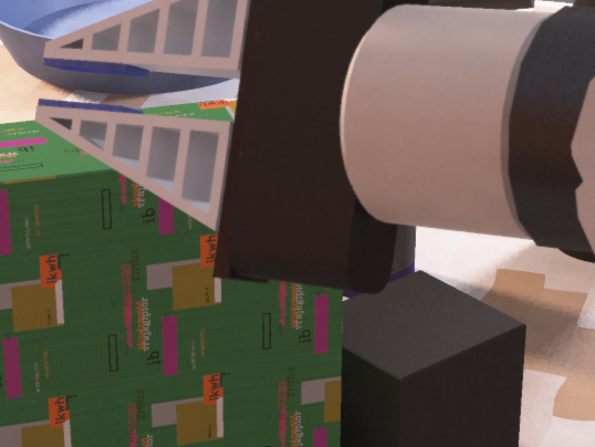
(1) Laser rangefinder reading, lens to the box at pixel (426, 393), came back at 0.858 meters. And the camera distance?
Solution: 0.858 meters
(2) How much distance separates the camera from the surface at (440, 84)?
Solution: roughly 0.494 meters
